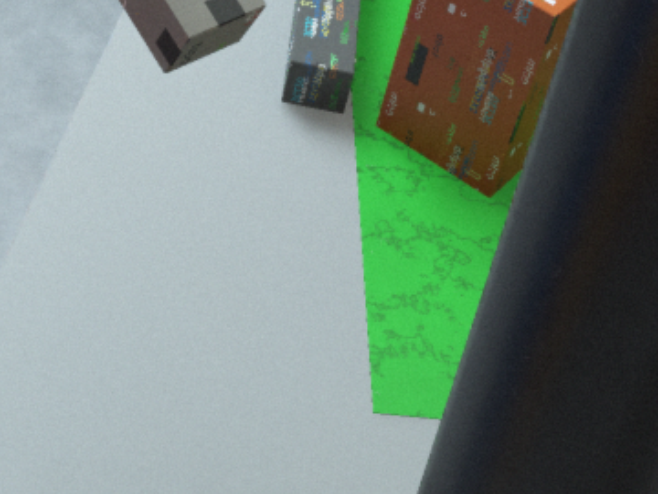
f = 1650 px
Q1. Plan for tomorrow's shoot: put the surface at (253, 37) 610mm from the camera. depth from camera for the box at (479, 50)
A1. 1012mm

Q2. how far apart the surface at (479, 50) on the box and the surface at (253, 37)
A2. 195mm

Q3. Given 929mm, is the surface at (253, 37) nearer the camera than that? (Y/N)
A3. N

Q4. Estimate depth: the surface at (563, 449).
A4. 496mm

